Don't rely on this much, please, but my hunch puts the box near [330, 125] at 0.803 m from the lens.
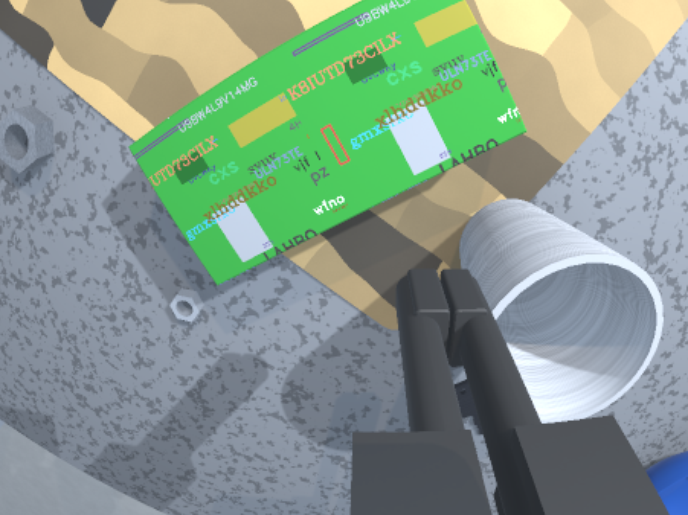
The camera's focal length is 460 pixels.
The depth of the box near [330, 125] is 0.168 m.
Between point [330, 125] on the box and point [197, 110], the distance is 0.053 m.
